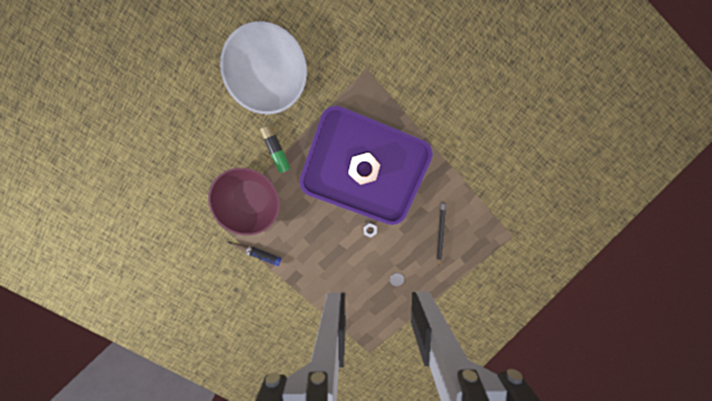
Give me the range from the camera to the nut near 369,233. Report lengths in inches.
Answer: roughly 17.5 in
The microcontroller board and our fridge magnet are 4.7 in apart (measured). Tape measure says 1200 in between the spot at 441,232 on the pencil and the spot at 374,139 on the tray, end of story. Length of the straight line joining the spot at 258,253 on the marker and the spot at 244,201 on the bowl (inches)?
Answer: roughly 3.3 in
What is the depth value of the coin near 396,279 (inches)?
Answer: roughly 18.5 in
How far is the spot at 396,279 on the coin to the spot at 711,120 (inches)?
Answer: roughly 20.5 in
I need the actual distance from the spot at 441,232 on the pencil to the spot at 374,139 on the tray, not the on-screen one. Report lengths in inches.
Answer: Roughly 6.9 in. The 1200 in figure must have the wrong number or unit.
